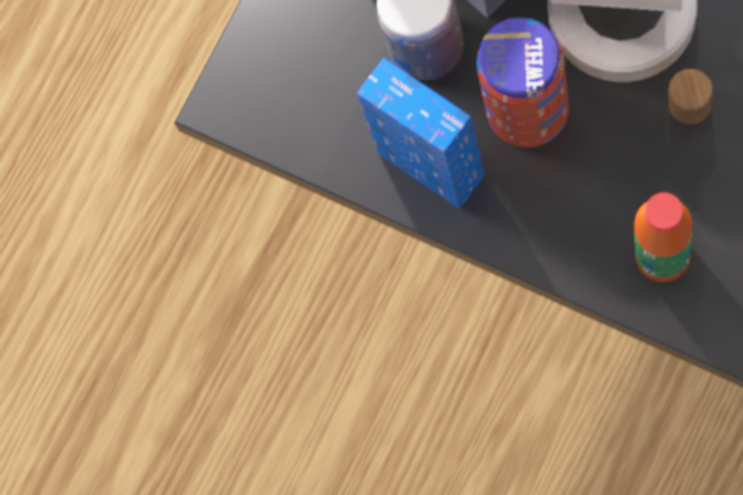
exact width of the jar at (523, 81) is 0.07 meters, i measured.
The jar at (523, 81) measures 0.07 meters across.
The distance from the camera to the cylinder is 2.24 meters.
